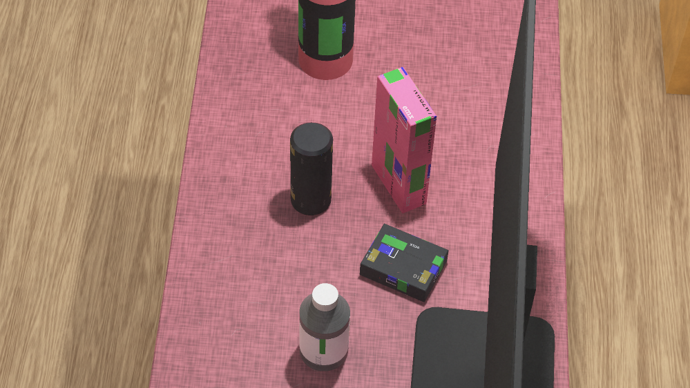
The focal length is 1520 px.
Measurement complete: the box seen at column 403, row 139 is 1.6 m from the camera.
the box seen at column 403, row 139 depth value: 1.6 m
